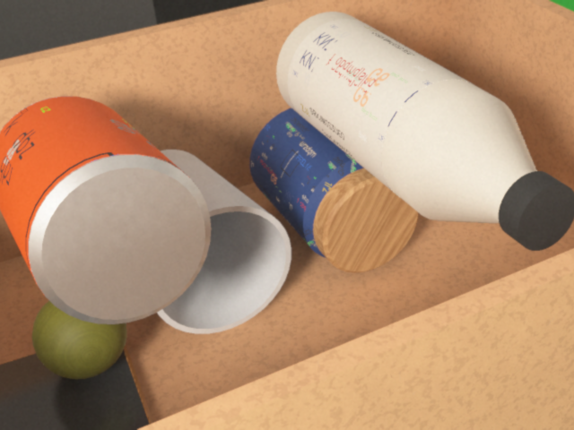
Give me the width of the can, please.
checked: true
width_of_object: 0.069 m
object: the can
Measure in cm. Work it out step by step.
True size ≈ 6.9 cm (as stated)
No estimate is needed, so the answer is 6.9 cm.
